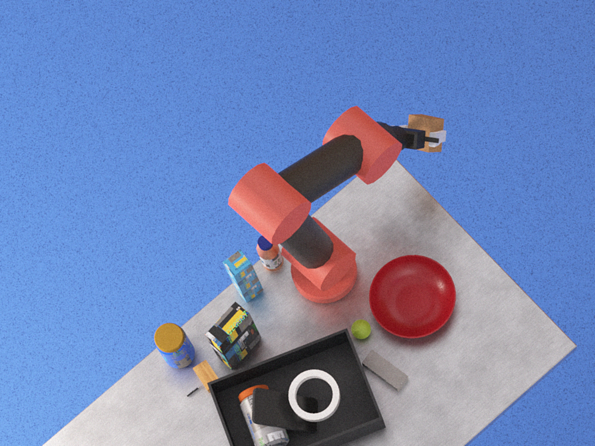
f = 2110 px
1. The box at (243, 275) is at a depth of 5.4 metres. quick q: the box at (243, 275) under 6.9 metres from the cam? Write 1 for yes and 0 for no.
1
